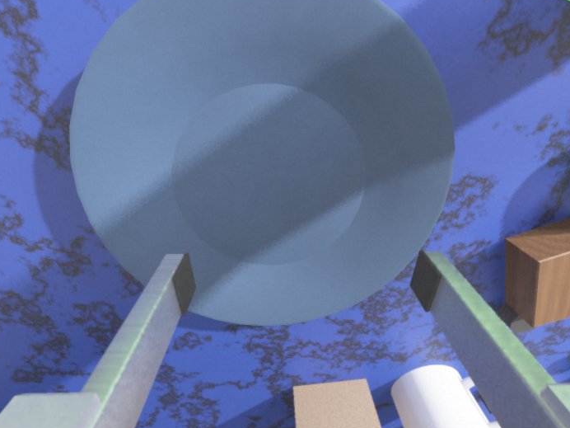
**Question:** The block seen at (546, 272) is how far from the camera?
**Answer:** 21.5 cm.

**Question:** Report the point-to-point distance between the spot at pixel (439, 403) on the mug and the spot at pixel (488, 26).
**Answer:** 35.4 cm.

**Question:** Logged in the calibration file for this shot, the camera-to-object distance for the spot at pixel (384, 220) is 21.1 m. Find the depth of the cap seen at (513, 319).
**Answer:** 26.8 cm.

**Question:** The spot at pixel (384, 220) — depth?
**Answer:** It looks closer to 21.1 cm, so I'd double-check that 21.1 m.

